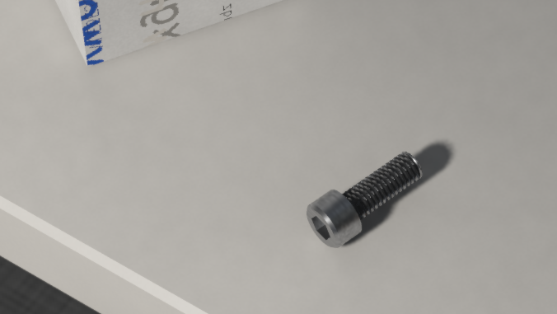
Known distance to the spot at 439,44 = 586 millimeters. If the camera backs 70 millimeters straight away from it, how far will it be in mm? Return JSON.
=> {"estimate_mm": 656}
